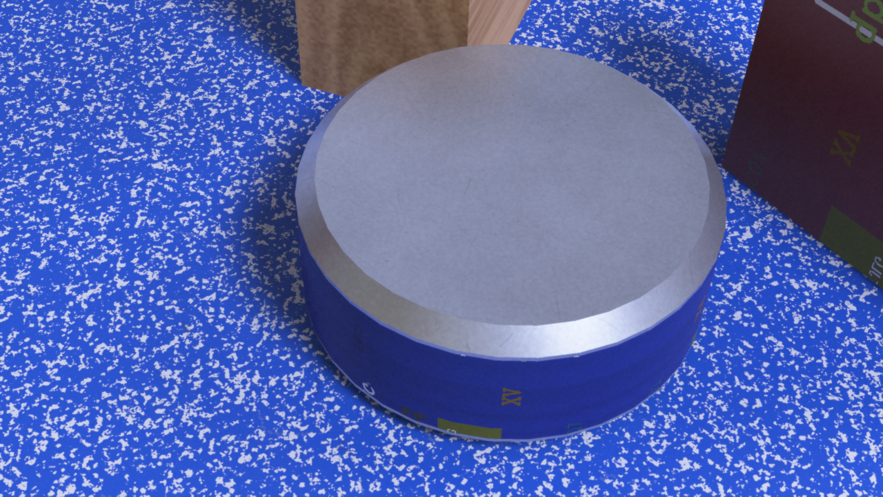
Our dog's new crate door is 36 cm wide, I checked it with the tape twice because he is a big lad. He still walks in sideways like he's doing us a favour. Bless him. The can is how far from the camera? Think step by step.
True size ≈ 8.0 cm
Edges: (299, 242), (721, 242)
Size in pixels = 721 − 299 = 422 px
Focal length ≈ 1260 px
Depth = focal length × true size ÷ size in pixels = 1260 × 8.0 ÷ 422 = 23.9 cm
